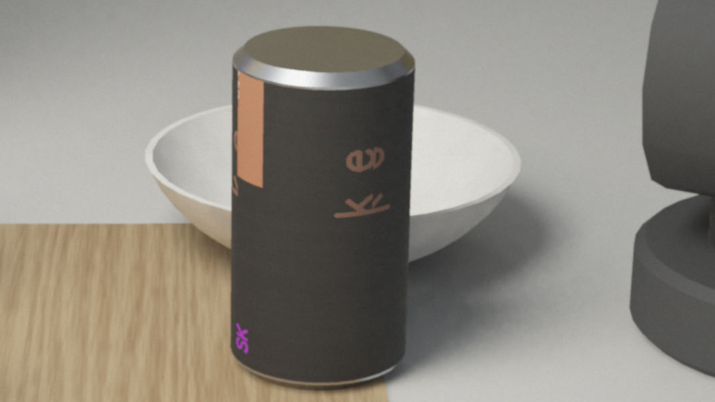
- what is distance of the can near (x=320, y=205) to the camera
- 0.83 meters
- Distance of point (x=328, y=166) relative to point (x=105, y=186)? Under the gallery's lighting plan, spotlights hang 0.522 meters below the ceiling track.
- 0.255 meters
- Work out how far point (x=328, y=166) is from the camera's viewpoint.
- 0.825 meters
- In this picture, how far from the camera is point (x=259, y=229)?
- 0.842 meters
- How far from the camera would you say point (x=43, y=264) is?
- 0.967 meters
